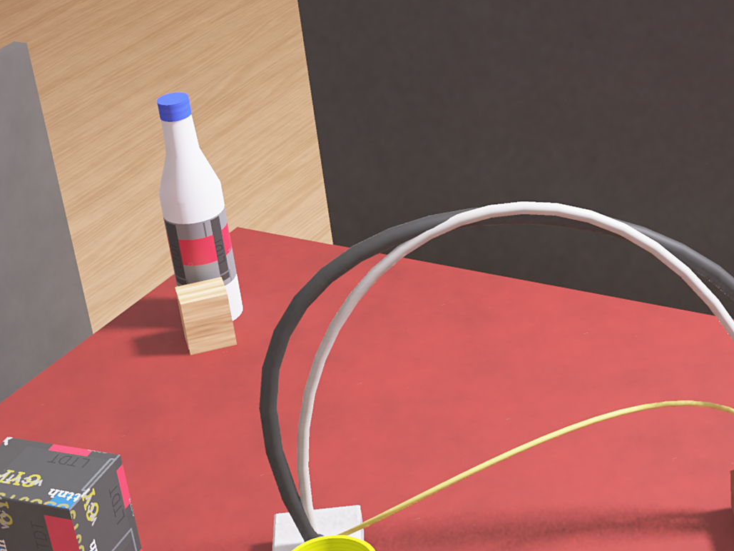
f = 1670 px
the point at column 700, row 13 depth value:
1.6 meters
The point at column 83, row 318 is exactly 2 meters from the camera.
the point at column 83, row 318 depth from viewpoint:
2 meters
